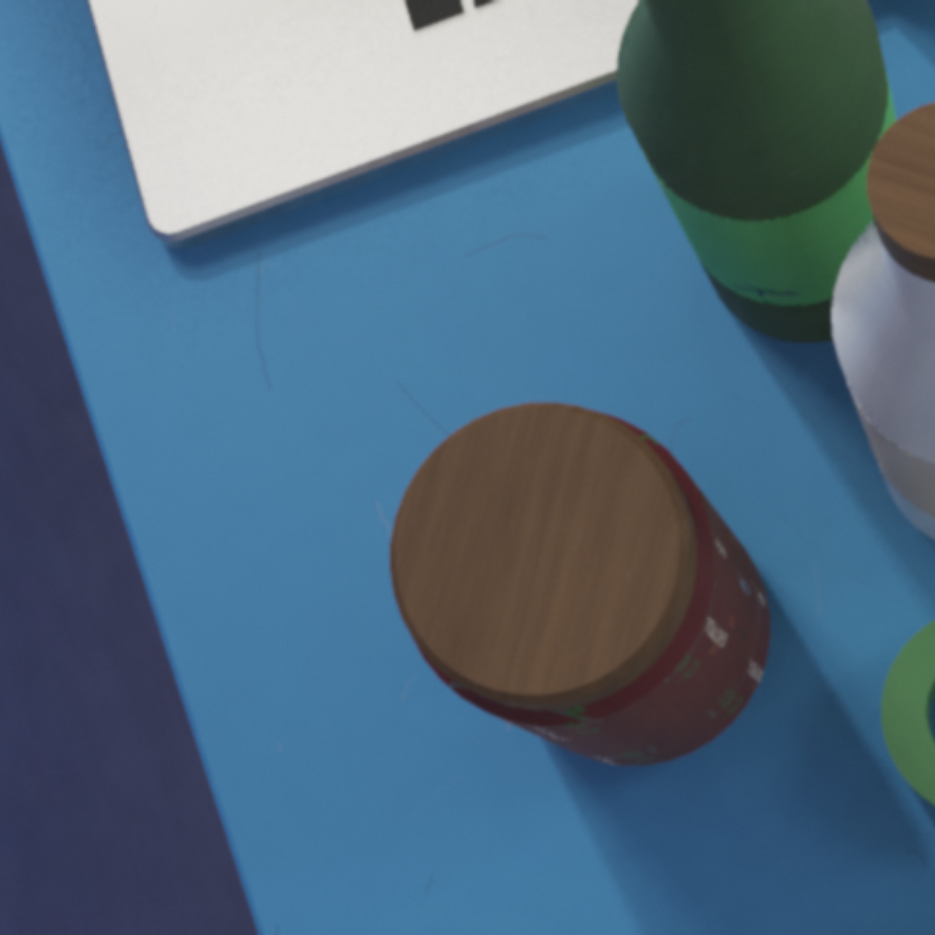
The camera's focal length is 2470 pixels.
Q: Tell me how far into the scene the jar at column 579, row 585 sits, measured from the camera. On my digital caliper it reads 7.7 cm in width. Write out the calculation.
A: Real span ≈ 7.7 cm (from the question)
Edge pixels: (513, 723), (654, 441)
Span in pixels = sqrt((654 - 513)^2 + (723 - 441)^2) = 315 px
Distance from the camera = focal length * real span / span in pixels = 2470 * 7.7 / 315 = 60.4 cm
